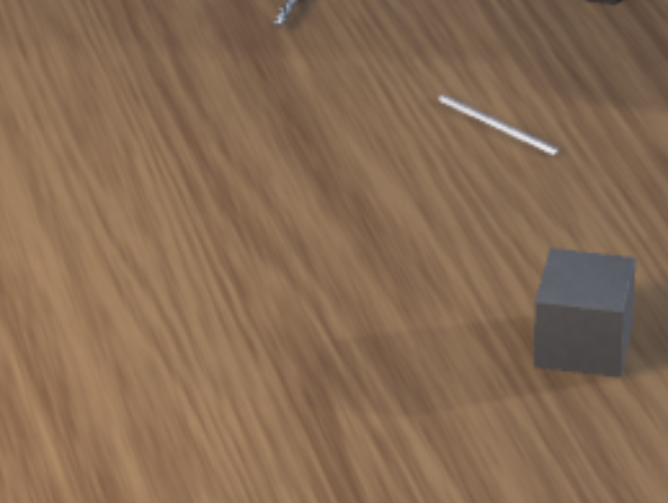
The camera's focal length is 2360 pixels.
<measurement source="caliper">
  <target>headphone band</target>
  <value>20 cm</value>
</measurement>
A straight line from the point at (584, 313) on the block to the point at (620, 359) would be 3.2 cm long.
